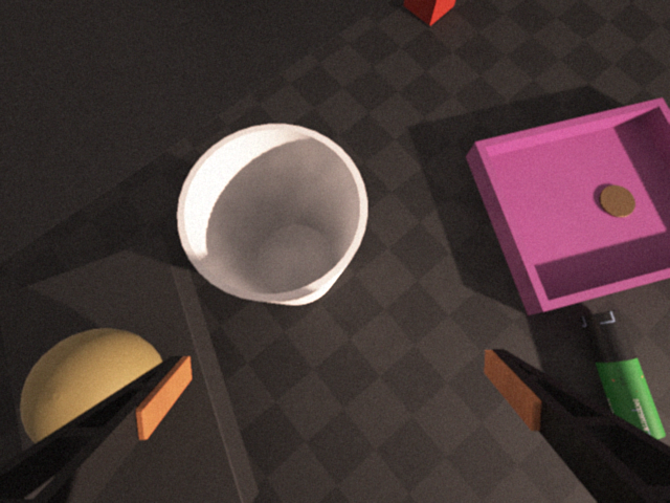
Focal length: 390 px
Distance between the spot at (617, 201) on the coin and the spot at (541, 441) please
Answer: Straight line: 16.5 centimeters.
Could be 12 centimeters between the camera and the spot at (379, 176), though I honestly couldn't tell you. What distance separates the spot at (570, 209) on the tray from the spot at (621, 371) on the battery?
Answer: Looks like 10.7 centimeters.
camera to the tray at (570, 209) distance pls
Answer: It's roughly 26.3 centimeters from the lens.
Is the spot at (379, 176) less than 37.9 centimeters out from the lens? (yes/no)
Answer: Yes
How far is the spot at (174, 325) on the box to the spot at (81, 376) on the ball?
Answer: approx 6.2 centimeters
